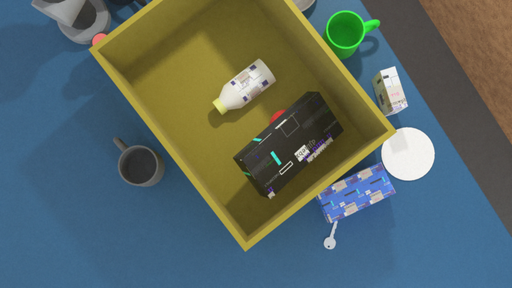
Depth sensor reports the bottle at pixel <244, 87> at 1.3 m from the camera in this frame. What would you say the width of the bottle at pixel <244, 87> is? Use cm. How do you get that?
Distance from the camera = 130.0 cm, as given
Edges: (234, 77), (251, 99)
Apparent size = √((251 - 234)² + (99 - 77)²) = 28 px
Focal length ≈ 690 px
Physical size = distance from the camera · apparent size / focal length = 130.0 · 28 / 690 = 5.3 cm
